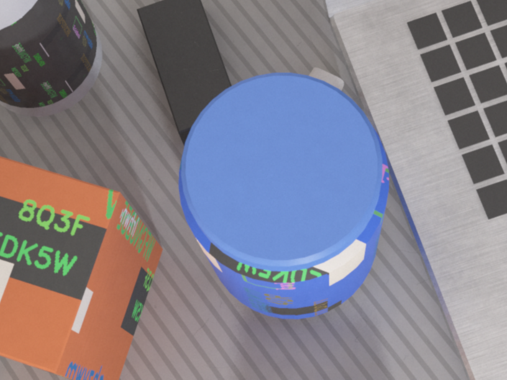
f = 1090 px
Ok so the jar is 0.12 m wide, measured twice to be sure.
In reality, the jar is 0.12 m wide.
